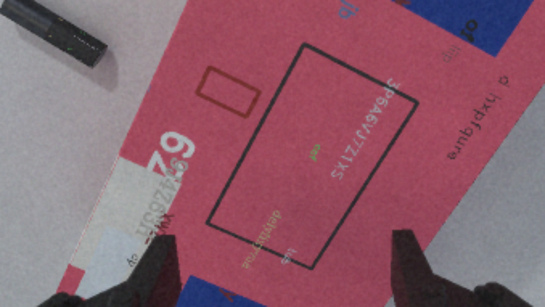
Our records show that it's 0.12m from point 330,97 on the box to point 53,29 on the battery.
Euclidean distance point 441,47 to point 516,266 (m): 0.159
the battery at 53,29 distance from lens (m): 0.213
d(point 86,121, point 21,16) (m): 0.05
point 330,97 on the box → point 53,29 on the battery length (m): 0.12
